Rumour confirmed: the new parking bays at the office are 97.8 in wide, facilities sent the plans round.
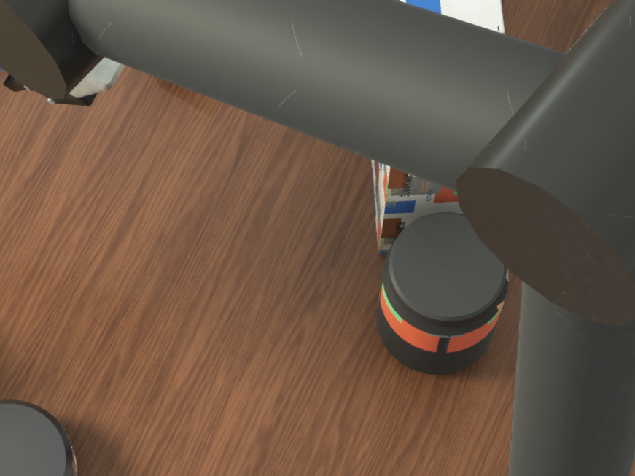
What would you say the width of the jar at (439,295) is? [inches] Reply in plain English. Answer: Around 3 in, I'd say.
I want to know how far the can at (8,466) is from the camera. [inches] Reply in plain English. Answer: Roughly 46 in from the viewpoint.
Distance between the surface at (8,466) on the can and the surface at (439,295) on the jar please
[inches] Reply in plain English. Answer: About 11.5 in, straight-line.
